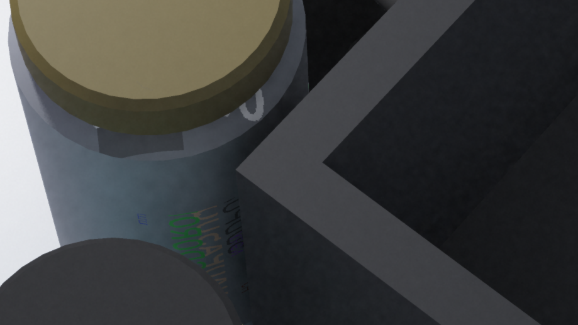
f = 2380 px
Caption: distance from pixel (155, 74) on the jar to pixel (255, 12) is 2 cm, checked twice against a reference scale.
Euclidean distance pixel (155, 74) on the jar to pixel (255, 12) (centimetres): 2
